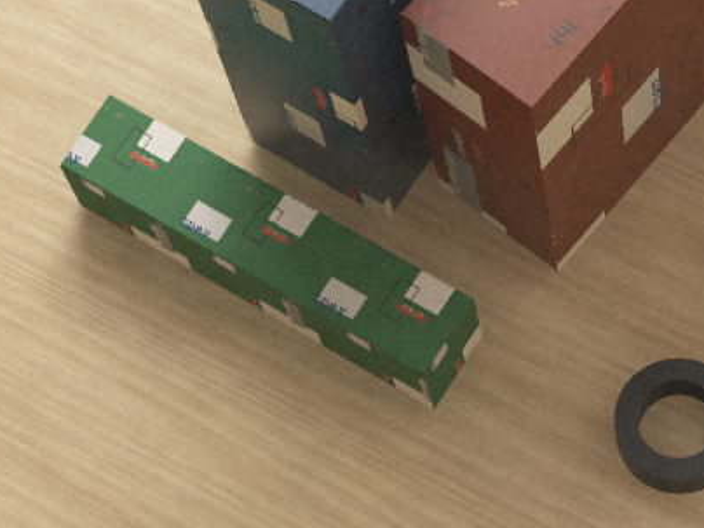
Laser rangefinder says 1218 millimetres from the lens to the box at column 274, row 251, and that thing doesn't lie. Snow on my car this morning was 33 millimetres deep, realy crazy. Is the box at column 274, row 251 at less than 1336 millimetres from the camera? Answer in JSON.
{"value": true}

